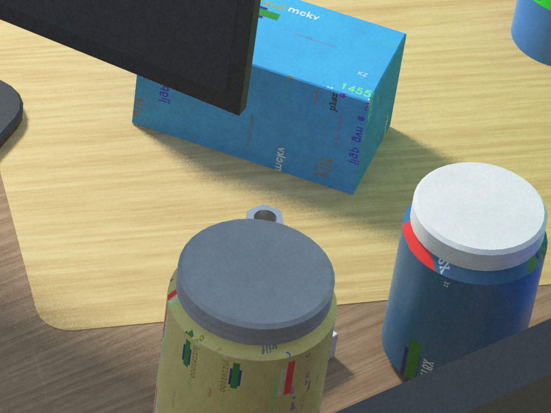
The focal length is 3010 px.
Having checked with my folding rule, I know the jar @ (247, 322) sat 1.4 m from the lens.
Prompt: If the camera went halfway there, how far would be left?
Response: 0.7 m

